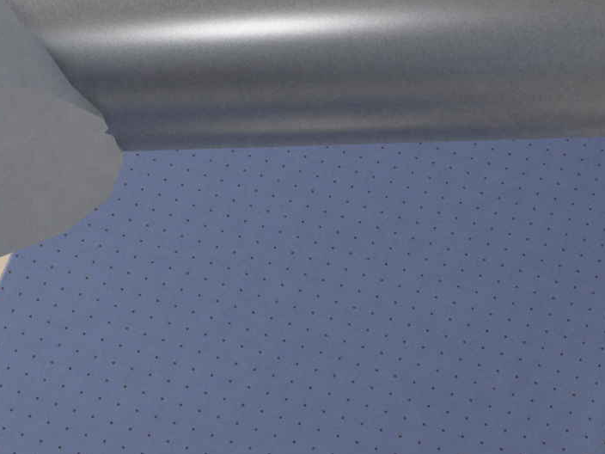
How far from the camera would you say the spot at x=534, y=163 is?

74.5 centimetres

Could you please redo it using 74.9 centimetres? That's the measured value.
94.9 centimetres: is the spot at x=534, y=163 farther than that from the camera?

nope

